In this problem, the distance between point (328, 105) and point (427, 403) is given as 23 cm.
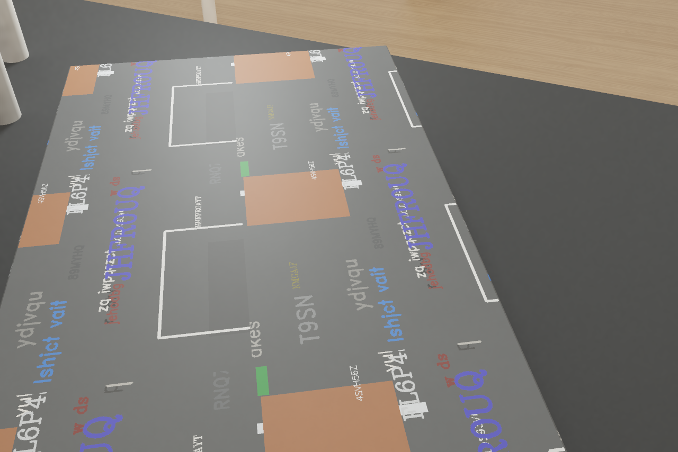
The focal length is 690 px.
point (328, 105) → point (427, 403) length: 23 cm
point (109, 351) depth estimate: 29 cm
